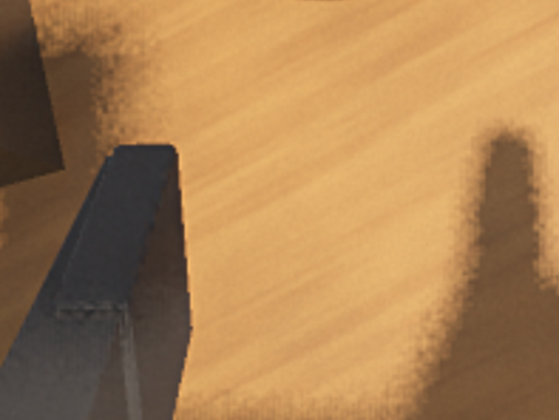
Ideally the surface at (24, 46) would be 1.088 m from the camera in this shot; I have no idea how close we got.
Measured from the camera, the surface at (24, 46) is 0.301 m away.
